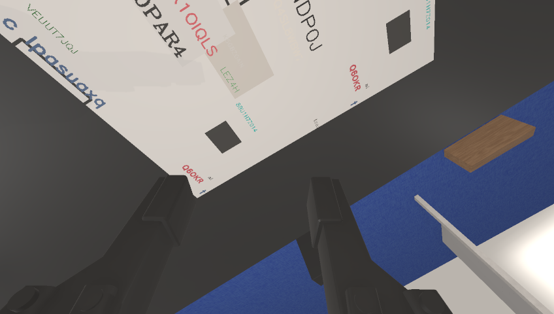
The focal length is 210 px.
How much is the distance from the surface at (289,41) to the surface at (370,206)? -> 2021 mm
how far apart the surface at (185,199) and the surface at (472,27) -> Somewhere around 307 mm.
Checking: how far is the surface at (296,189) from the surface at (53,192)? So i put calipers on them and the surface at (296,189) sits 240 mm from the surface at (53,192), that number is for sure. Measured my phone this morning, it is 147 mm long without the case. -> 240 mm
